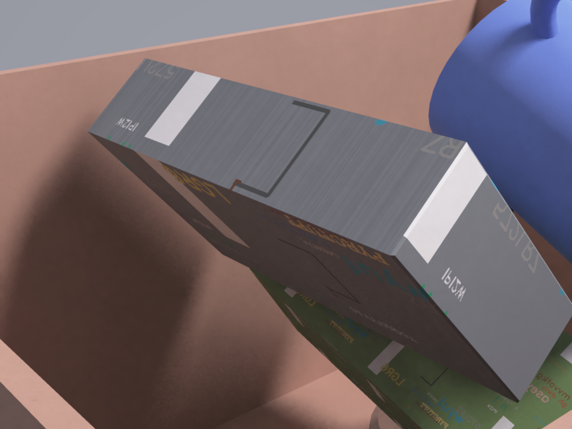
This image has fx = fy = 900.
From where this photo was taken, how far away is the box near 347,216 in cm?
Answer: Around 26.3 centimetres.
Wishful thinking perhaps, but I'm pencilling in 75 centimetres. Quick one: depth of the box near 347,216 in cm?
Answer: 26.3 centimetres.
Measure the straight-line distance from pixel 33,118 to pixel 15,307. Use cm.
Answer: It's about 8.6 centimetres.
